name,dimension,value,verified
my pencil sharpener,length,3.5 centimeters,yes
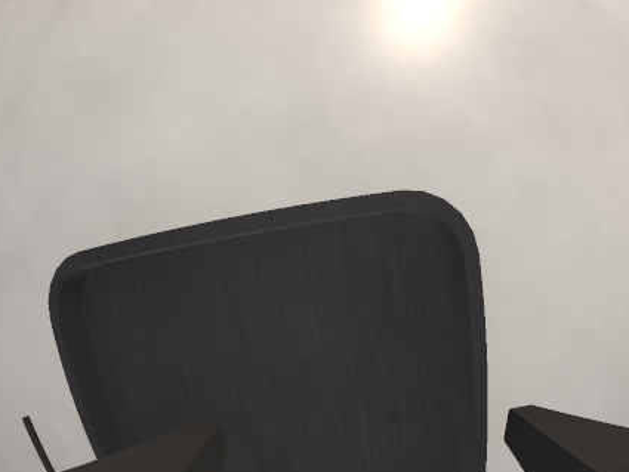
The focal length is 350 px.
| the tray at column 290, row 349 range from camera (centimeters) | 10.3 |
